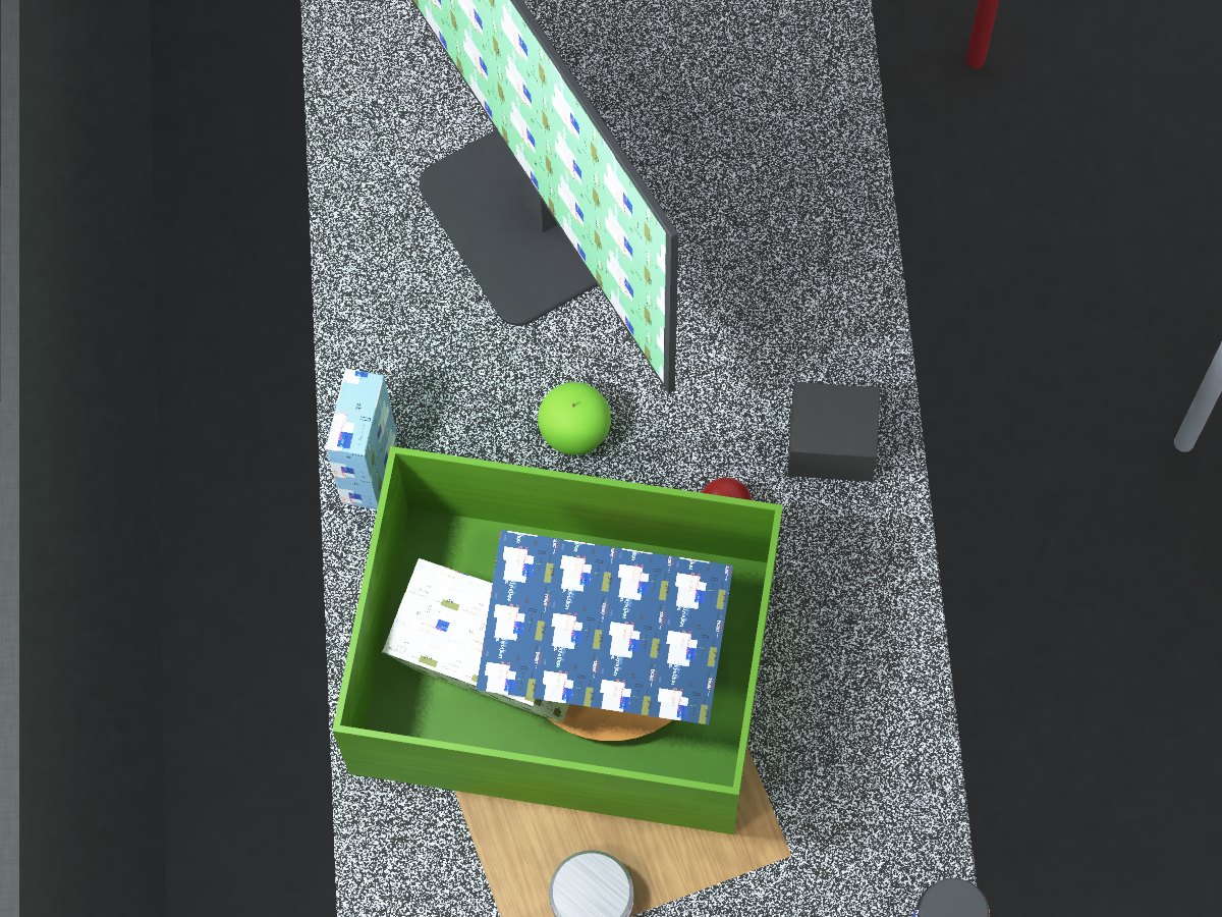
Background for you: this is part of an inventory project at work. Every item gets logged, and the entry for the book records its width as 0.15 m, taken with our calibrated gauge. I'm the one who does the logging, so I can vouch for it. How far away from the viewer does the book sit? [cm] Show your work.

Actual size ≈ 15.0 cm (as stated)
Edge pixels: (592, 706), (616, 547)
Size in the image = √((616 − 592)² + (706 − 547)²) = 161 px
Focal length ≈ 2850 px
Distance = focal length × actual size ÷ size in the image = 2850 × 15.0 ÷ 161 = 265.5 cm
